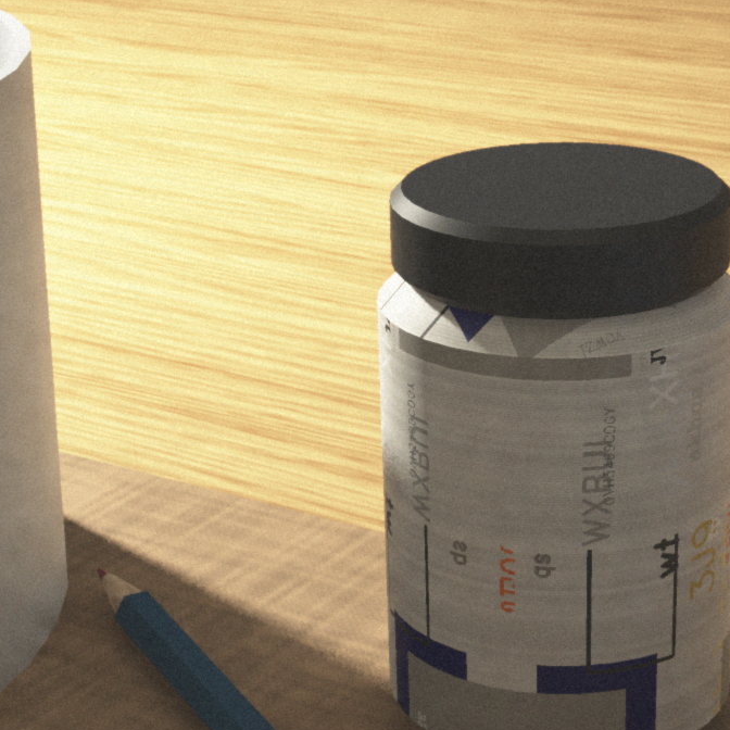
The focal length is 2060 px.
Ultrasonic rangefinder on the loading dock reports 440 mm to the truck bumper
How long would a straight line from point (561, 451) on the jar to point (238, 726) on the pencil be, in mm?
80 mm.

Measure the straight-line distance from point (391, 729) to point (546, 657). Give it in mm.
44 mm.

